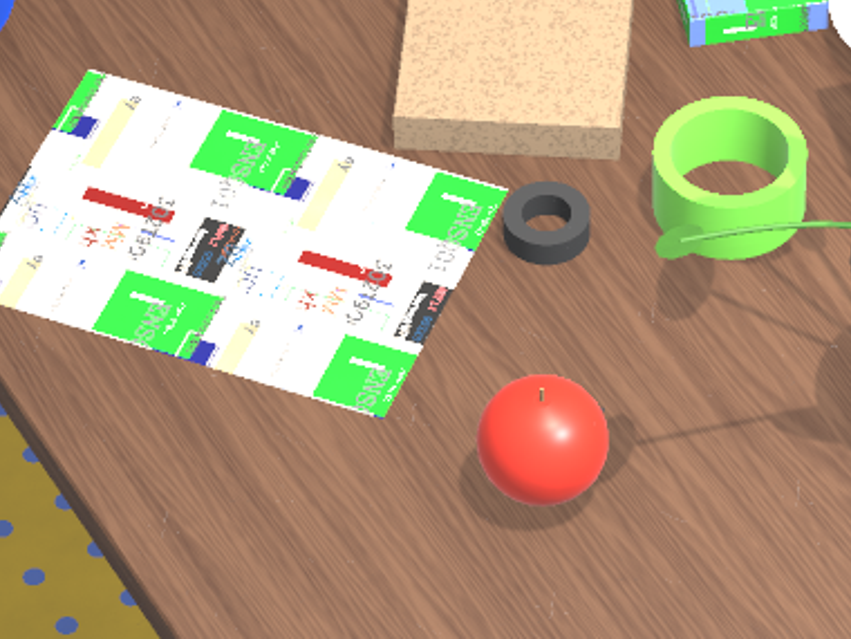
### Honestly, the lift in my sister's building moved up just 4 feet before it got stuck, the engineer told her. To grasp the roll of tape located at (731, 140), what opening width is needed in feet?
I'd estimate 0.3 feet.

